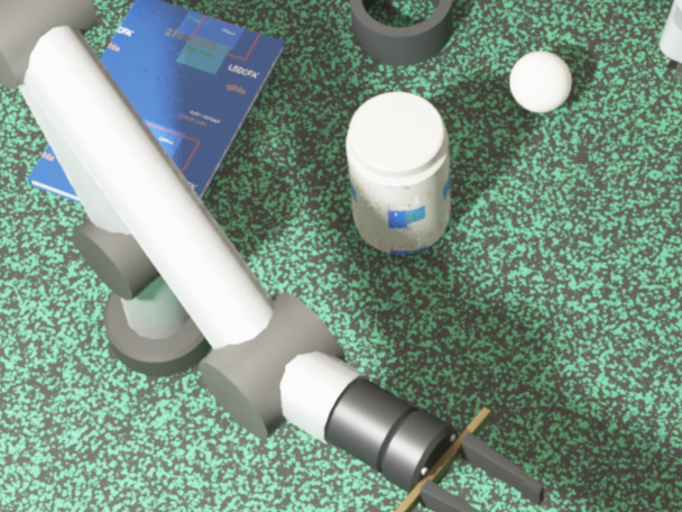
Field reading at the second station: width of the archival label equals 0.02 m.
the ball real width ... 0.05 m
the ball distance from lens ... 1.97 m
